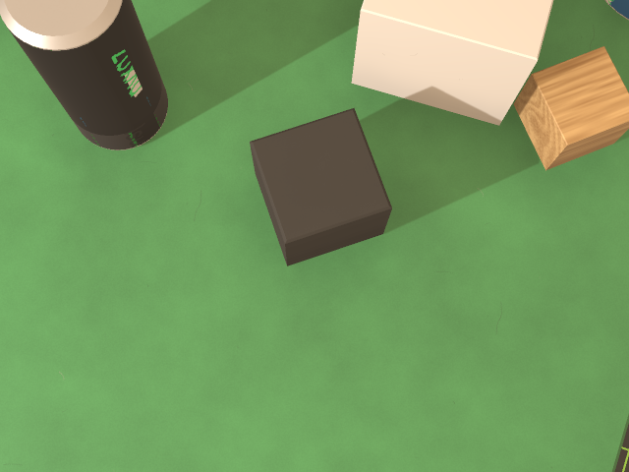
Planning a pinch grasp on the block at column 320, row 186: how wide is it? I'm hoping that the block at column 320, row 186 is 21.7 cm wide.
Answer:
5.7 cm
